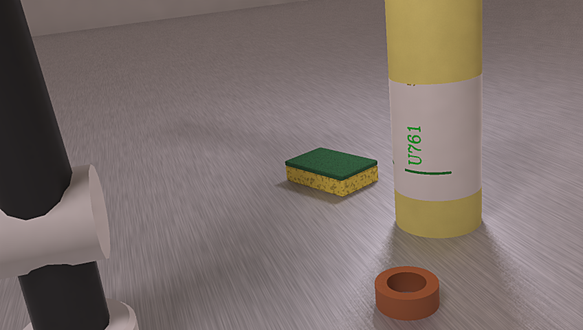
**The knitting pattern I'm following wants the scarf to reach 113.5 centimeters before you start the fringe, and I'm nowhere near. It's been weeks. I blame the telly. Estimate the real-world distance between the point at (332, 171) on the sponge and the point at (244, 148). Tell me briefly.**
Just about 24.8 centimeters.

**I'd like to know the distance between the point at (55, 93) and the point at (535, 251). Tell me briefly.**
Looks like 134.5 centimeters.

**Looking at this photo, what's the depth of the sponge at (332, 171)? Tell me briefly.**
Approximately 71.7 centimeters.

